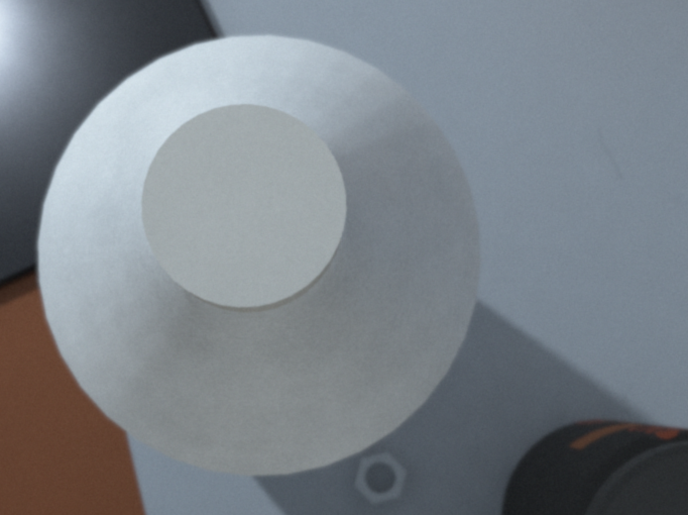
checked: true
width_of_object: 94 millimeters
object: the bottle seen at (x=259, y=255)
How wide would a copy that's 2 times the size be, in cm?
Going by the figure you gave, it's 18.8 cm.
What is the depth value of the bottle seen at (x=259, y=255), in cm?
Depth: 23.6 cm.
